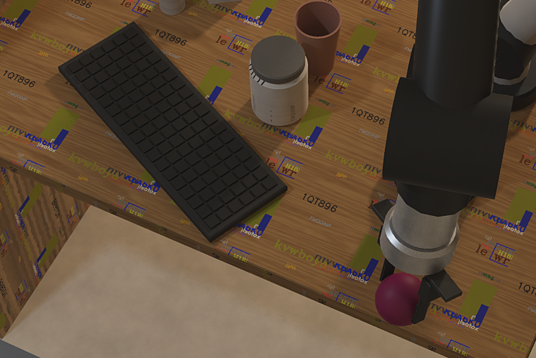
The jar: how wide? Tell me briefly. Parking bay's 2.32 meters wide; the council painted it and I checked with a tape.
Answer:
Roughly 0.08 meters.
